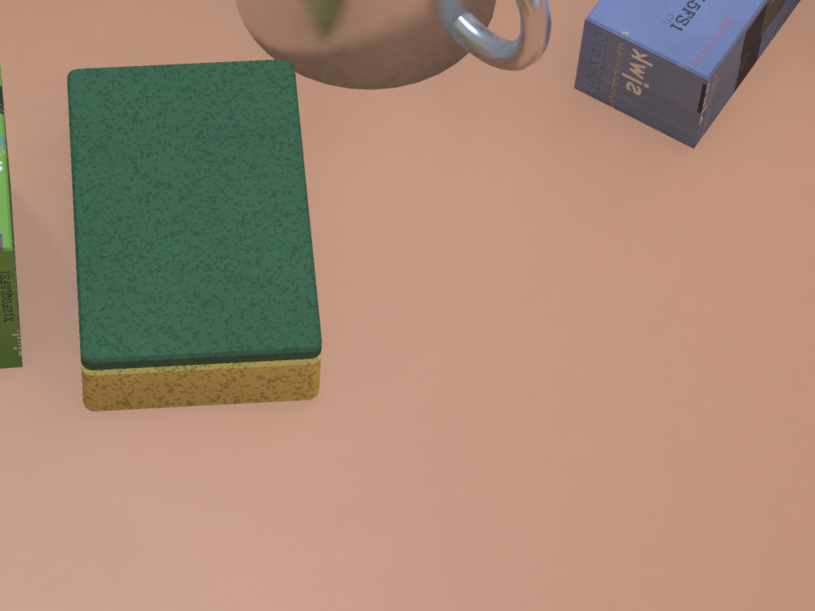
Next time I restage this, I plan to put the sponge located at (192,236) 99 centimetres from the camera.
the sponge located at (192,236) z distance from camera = 99.8 centimetres
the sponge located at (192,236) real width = 7.4 centimetres
